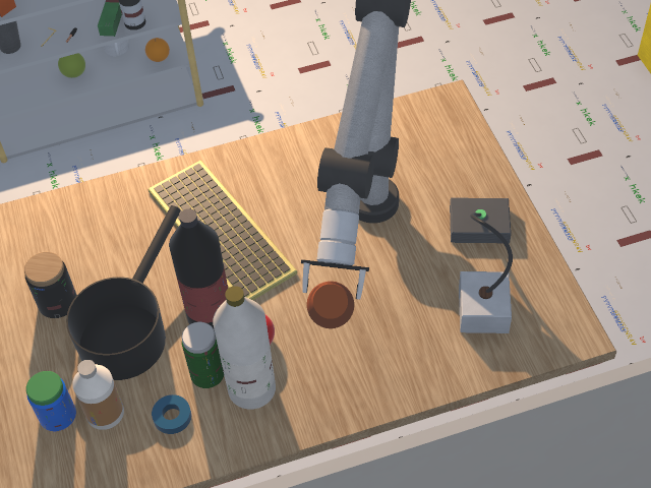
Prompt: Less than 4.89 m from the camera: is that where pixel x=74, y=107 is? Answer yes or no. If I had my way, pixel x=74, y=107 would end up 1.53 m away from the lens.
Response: yes

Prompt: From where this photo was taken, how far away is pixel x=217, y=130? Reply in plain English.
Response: Pixel x=217, y=130 sits about 3.4 m away.

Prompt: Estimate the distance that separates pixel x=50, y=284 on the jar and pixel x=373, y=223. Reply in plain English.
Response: Approximately 0.65 m.

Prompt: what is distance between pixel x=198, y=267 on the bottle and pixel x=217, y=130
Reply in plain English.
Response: It comes to 1.49 m.

